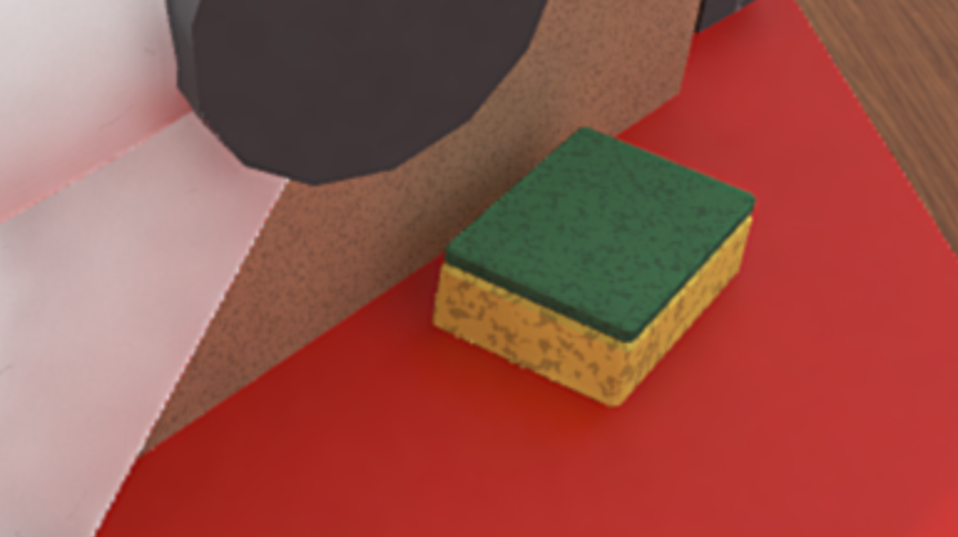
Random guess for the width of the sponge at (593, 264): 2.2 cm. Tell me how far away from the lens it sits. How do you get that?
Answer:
True size ≈ 7.1 cm
Endpoints: (485, 210), (702, 310)
Size in pixels = √((702 - 485)² + (310 - 210)²) = 239 px
Focal length ≈ 2340 px
Distance = focal length · true size / size in pixels = 2340 · 7.1 / 239 = 69.5 cm
